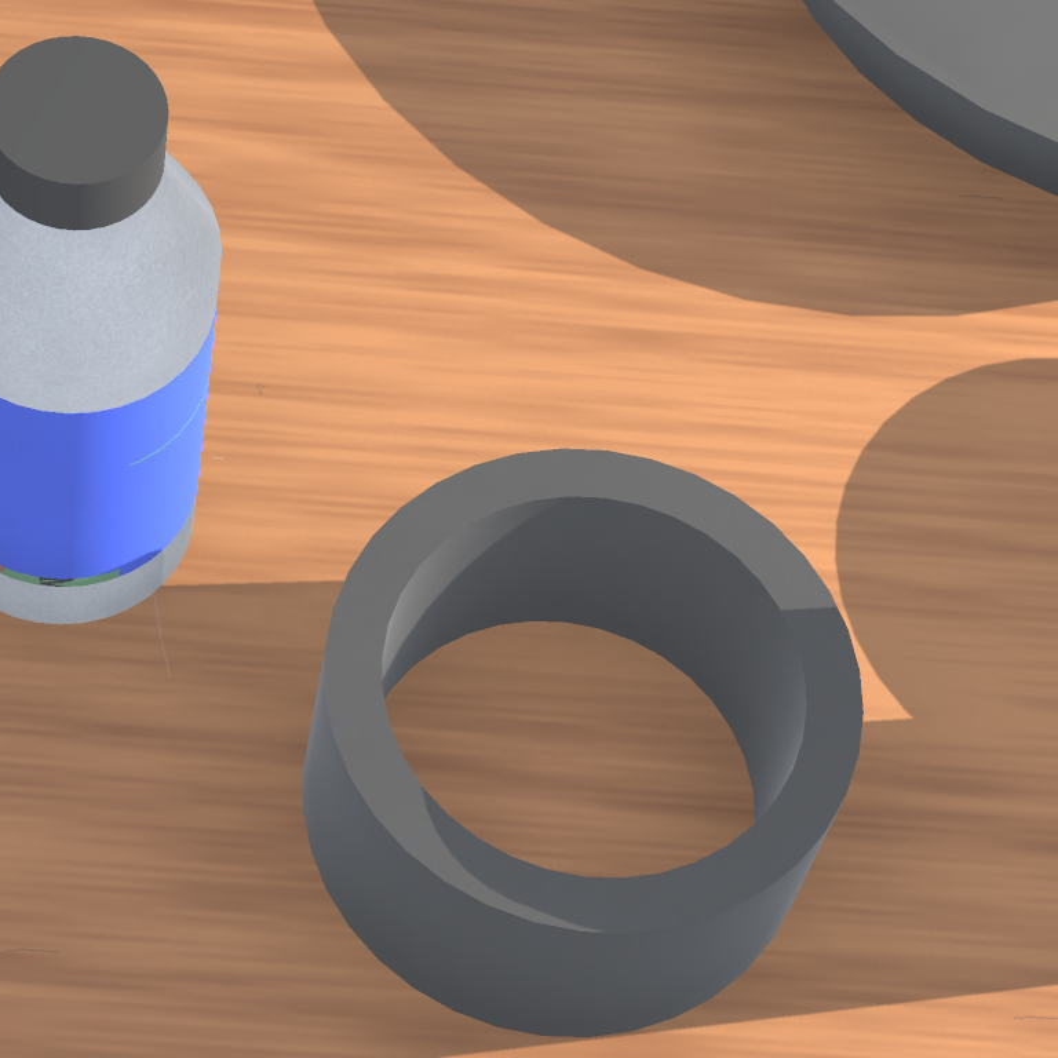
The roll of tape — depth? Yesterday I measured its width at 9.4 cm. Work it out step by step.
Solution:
Real span = 9.4 cm, as given
Edge pixels: (317, 691), (843, 797)
Span in pixels = √((843 - 317)² + (797 - 691)²) = 537 px
Focal length ≈ 3490 px
Distance from the camera = focal length · real span / span in pixels = 3490 · 9.4 / 537 = 61.1 cm
